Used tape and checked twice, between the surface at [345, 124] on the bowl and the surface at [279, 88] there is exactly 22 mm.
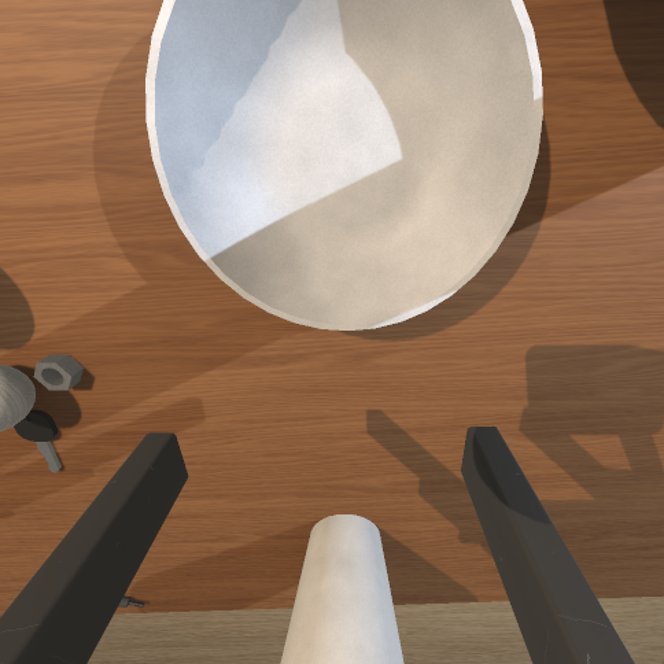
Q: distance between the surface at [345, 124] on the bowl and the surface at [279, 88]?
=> 22 mm
